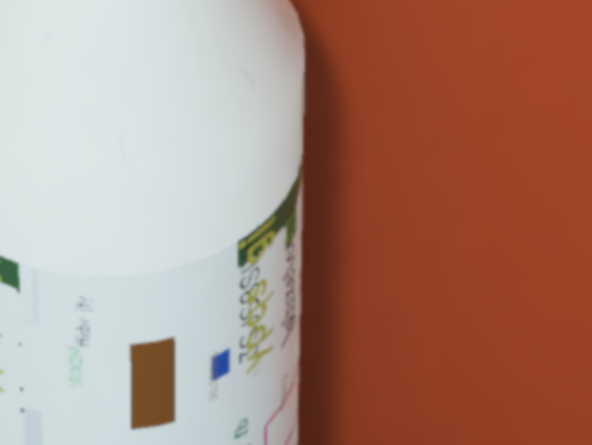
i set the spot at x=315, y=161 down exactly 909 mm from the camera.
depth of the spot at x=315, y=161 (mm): 909
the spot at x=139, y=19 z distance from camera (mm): 827
